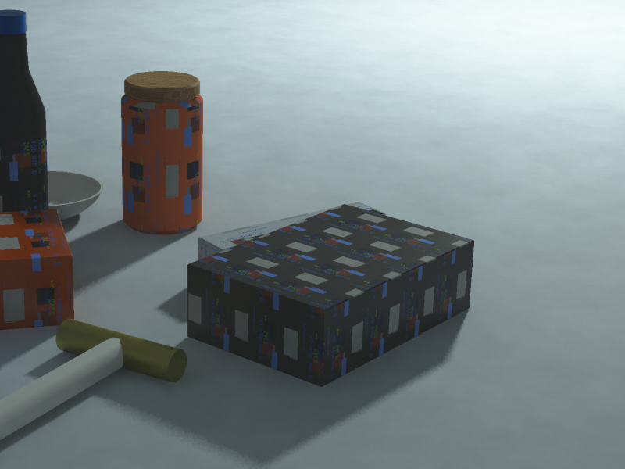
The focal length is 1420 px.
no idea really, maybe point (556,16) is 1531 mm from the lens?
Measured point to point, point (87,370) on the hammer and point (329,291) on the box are 199 mm apart.
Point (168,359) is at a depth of 1102 mm.
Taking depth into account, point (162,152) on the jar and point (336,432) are 449 mm apart.
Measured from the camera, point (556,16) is 2588 mm away.
